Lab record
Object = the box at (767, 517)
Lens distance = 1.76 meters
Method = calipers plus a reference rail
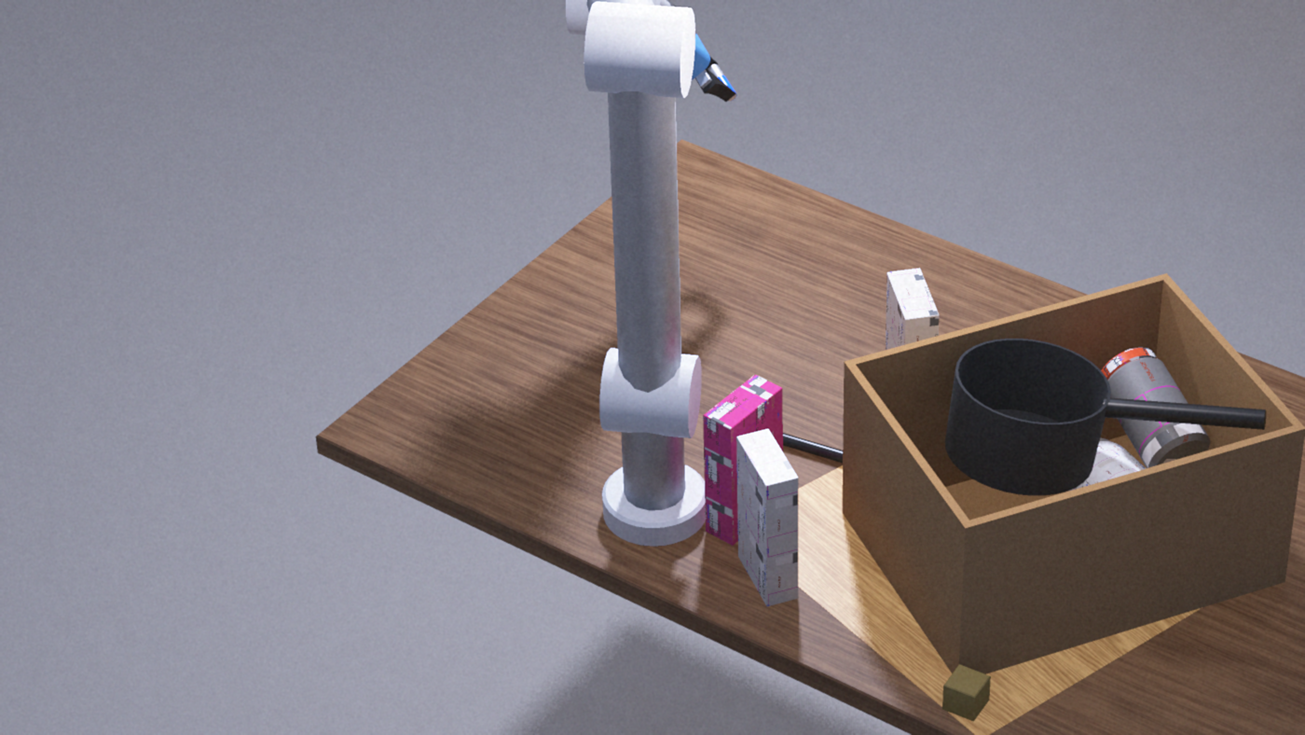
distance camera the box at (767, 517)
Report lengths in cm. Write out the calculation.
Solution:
Distance ≈ 176.0 cm (from the question)
There's nothing to calculate: the depth is 176.0 cm.
